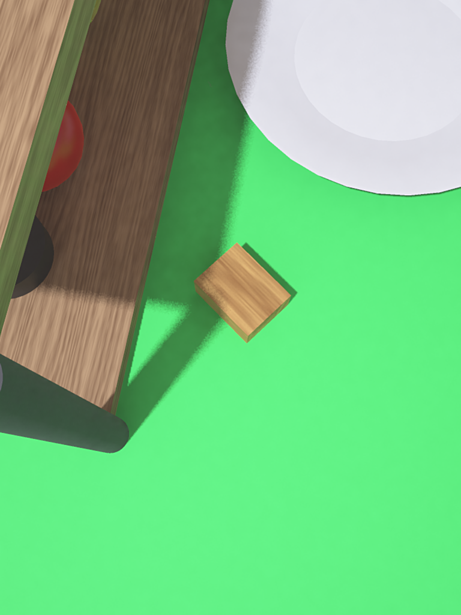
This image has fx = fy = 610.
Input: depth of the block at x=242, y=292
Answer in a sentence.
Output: The depth is 36.5 cm.
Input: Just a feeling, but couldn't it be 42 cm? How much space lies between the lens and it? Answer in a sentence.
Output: The block at x=242, y=292 sits about 36.5 cm away.
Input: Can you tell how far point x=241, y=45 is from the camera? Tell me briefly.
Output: Somewhere near 41.4 cm.
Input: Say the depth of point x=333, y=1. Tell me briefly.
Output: About 44.1 cm.
